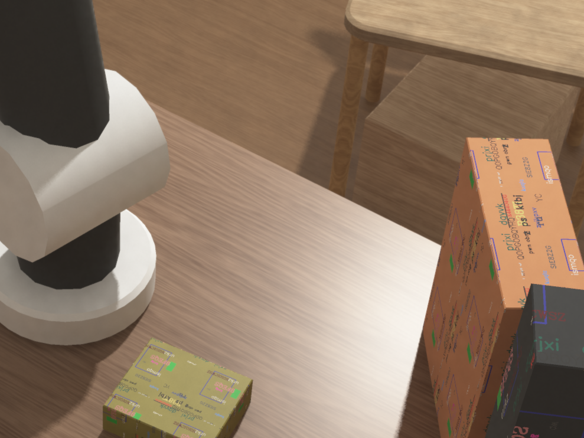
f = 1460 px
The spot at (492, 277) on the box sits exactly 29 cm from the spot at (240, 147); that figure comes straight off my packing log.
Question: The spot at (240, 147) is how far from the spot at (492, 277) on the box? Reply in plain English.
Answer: Based on your figure, 29 cm.

